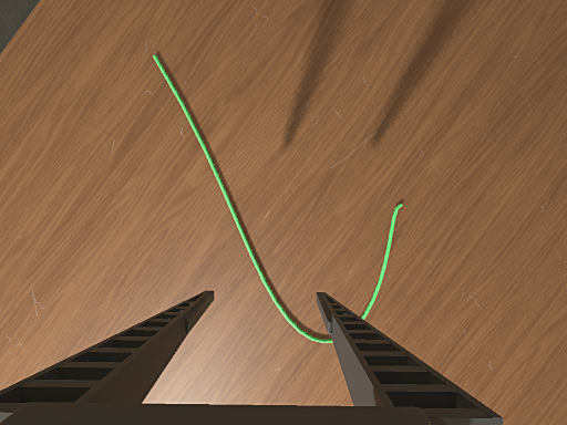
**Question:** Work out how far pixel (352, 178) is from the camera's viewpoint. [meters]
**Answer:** Maybe 0.187 meters.

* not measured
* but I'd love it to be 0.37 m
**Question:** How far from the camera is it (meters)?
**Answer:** I'd estimate 0.187 meters.

